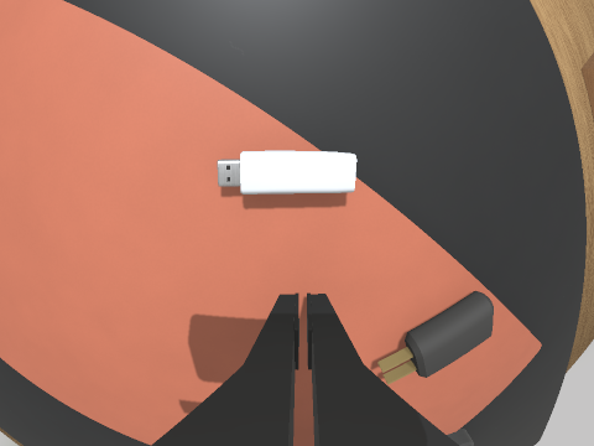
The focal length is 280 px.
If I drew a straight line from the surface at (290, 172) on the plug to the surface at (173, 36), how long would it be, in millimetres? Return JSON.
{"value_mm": 60}

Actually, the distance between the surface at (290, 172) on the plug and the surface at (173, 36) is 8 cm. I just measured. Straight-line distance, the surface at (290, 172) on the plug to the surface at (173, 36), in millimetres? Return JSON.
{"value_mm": 80}

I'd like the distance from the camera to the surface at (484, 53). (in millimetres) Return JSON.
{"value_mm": 110}

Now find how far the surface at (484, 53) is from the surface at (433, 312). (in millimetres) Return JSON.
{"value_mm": 161}

